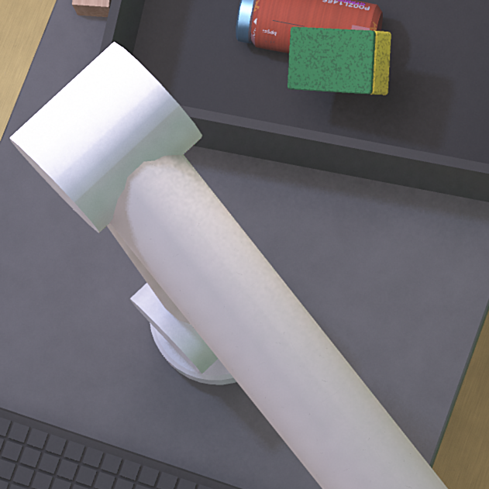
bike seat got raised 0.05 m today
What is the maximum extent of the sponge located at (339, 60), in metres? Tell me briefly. Estimated 0.1 m.
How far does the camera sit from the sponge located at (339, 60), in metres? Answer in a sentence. It's roughly 2.62 m from the lens.
